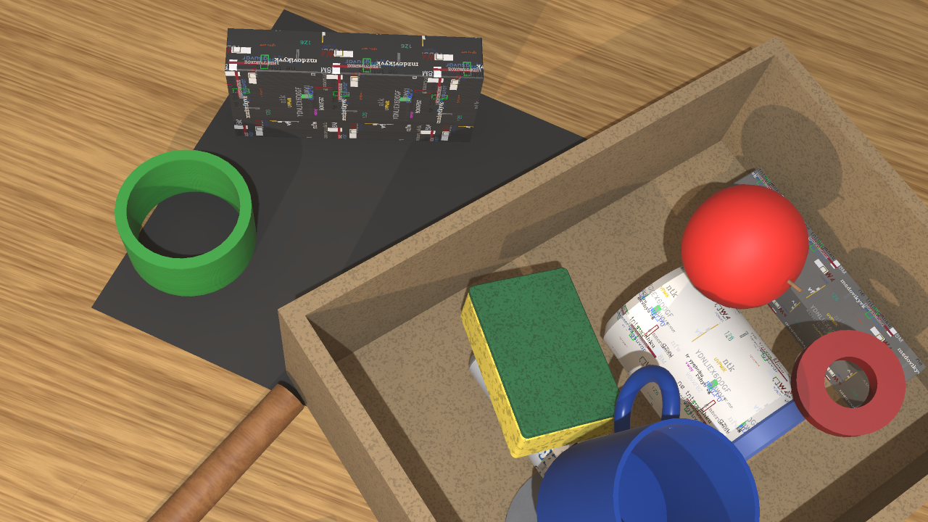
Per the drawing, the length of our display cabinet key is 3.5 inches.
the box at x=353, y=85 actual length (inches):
7
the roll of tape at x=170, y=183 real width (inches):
4
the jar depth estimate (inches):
27
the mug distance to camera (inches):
26
